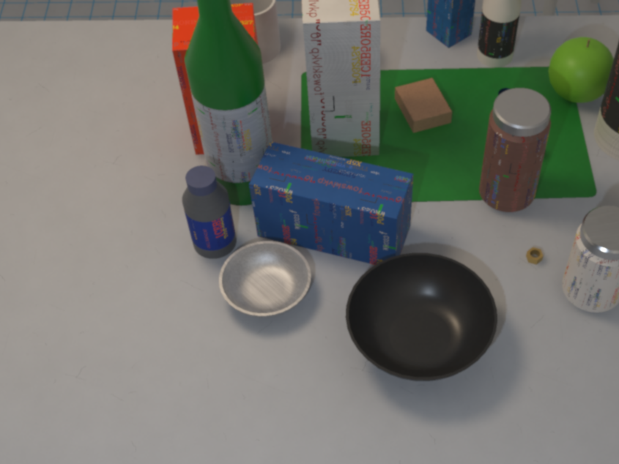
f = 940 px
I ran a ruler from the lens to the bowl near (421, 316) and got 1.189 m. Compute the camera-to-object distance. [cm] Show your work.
Distance from the camera = 118.9 cm, as given
Answer: 118.9 cm
